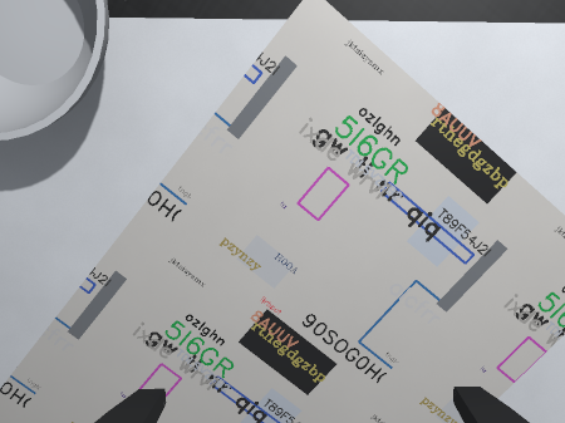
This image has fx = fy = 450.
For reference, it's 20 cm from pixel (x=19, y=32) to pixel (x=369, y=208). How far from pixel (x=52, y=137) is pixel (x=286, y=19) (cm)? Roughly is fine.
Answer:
14 cm.
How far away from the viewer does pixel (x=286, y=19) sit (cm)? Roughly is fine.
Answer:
23 cm.
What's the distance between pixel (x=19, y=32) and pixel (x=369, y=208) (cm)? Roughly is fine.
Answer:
20 cm.
